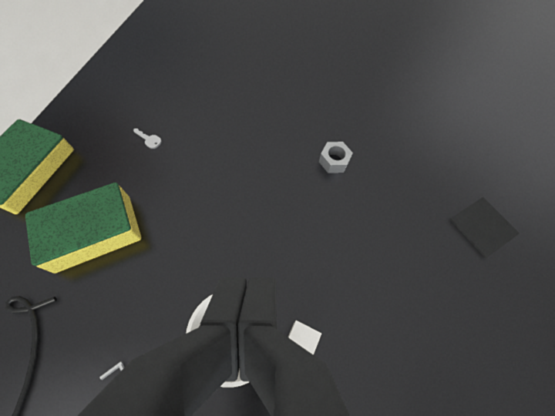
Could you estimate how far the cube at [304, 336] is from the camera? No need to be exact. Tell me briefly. 31 centimeters, roughly.
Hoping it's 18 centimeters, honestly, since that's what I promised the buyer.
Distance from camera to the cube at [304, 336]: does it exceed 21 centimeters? Yes
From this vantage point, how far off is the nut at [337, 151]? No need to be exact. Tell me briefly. About 44 centimeters.
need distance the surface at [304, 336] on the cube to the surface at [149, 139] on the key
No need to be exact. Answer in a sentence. That's roughly 34 centimeters.
